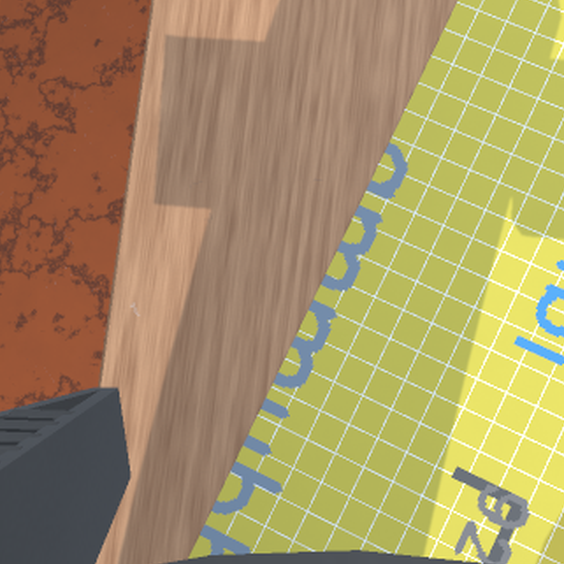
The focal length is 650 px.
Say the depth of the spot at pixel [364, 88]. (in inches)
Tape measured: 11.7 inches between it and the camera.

11.7 inches

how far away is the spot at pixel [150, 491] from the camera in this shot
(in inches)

11 inches

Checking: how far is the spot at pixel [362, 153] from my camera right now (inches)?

11.5 inches

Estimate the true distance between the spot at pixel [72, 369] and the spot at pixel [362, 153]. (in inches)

59.2 inches

